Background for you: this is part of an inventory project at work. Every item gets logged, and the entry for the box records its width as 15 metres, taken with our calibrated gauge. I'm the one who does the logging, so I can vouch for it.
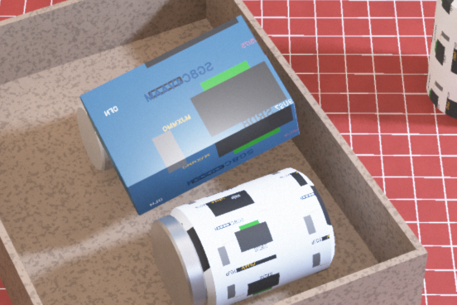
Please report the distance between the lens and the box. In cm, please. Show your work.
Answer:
15 metres can't be right, so I'll go by the picture.
Physical size ≈ 15.3 cm
Edges: (108, 156), (275, 71)
Size in pixels = √((275 − 108)² + (156 − 71)²) = 187 px
Focal length ≈ 1640 px
Distance from the camera = focal length × physical size ÷ size in pixels = 1640 × 15.3 ÷ 187 = 134.2 cm
